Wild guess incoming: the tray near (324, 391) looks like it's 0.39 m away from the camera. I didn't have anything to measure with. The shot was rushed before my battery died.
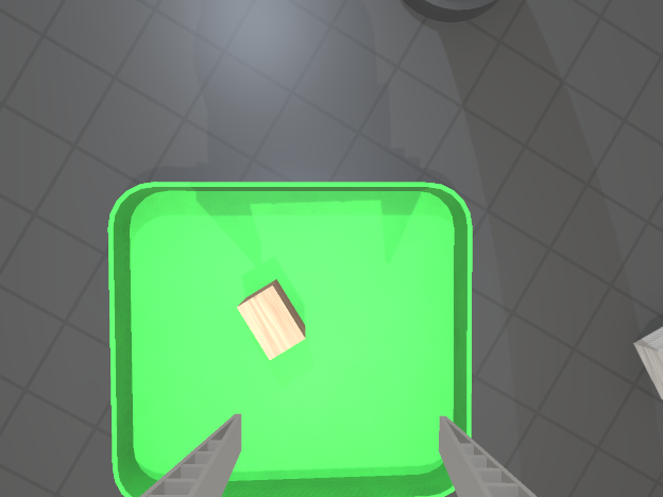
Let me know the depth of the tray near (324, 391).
Approximately 0.308 m

